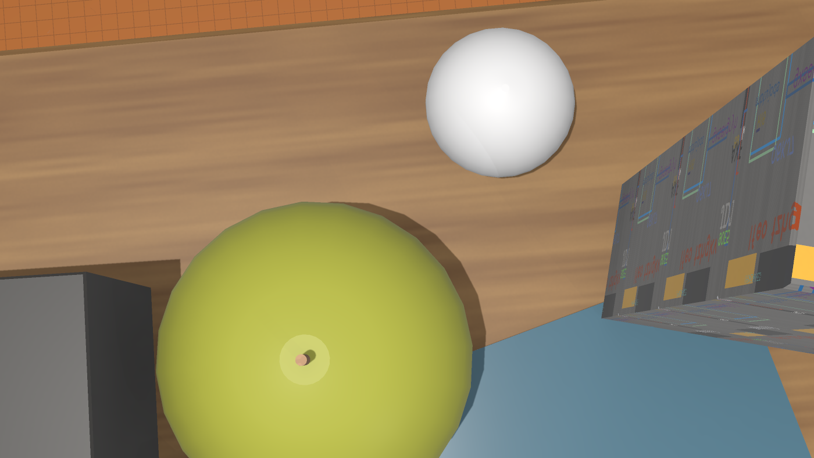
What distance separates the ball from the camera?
approx. 13.2 inches
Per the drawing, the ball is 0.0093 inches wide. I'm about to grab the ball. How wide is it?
0.0093 inches can't be right. It looks like about 1.5 inches.
